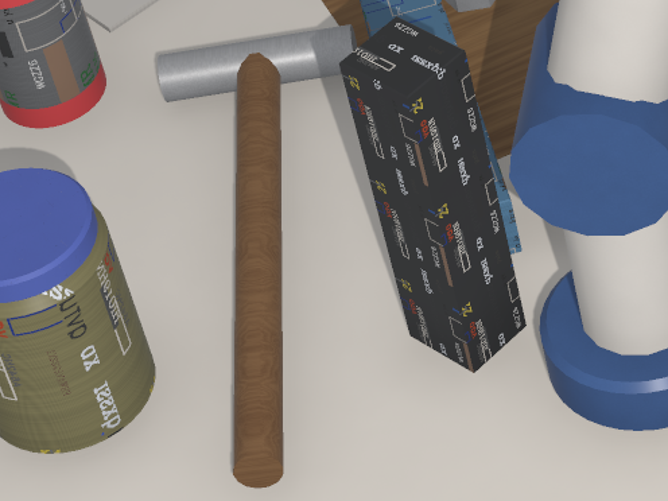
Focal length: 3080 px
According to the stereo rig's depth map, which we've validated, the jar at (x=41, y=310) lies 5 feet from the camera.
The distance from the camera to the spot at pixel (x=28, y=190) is 5 feet.
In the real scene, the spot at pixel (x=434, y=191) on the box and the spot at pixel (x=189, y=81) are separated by 1 foot, point to point.
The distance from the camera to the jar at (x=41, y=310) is 5 feet.
